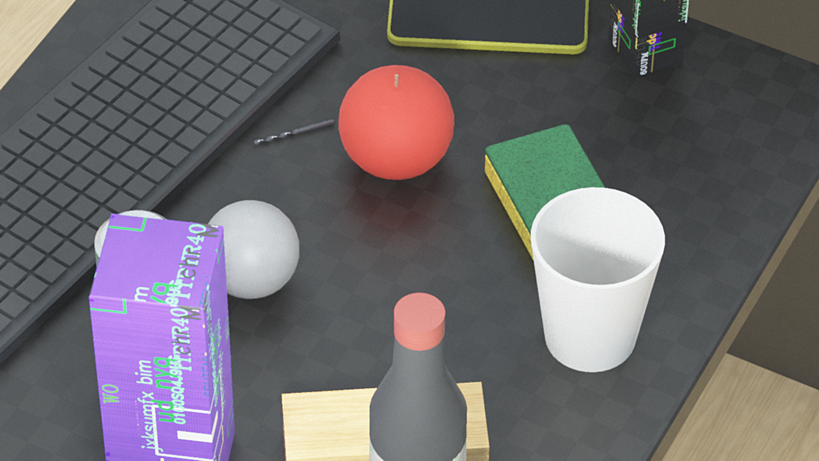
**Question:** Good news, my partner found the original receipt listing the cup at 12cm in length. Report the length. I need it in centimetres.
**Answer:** 12cm

